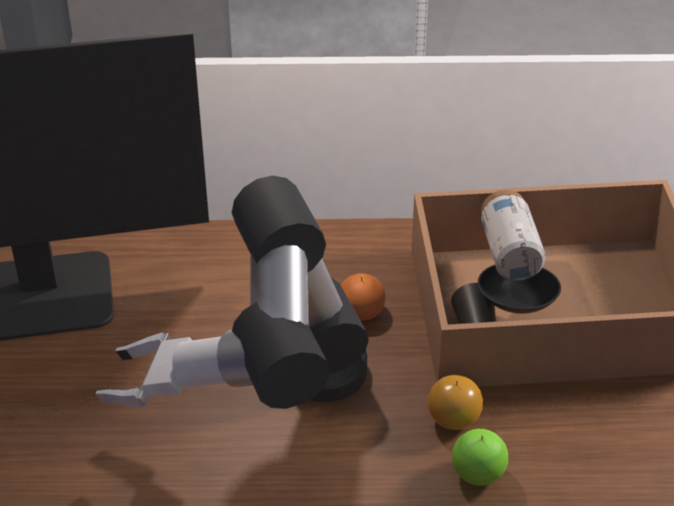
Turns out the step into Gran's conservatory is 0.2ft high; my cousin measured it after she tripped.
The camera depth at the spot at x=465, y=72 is 7.5ft.
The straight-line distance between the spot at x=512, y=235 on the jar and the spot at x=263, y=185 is 1.4ft.
